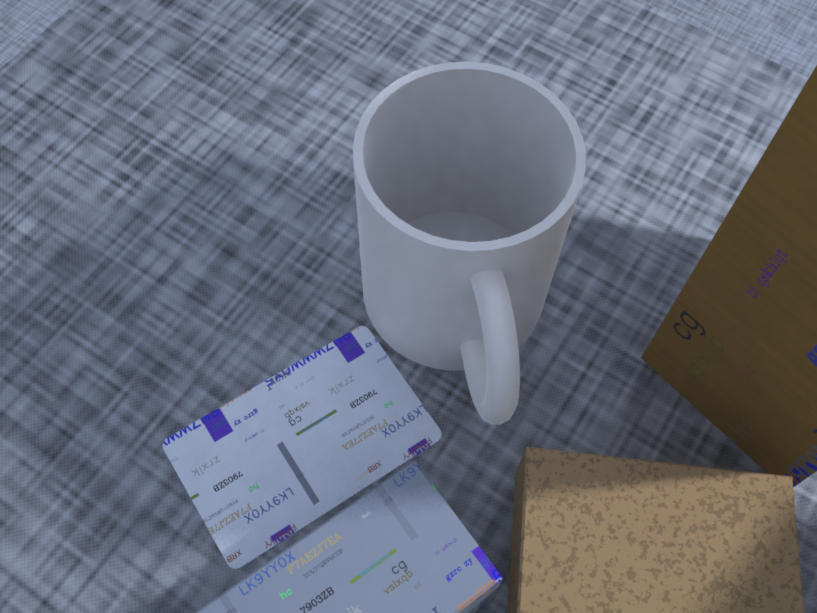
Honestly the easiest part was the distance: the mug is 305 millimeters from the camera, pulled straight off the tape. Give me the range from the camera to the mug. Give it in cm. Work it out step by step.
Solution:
Depth ~ 30.5 cm, as given
There's nothing to calculate: the depth is 30.5 cm.
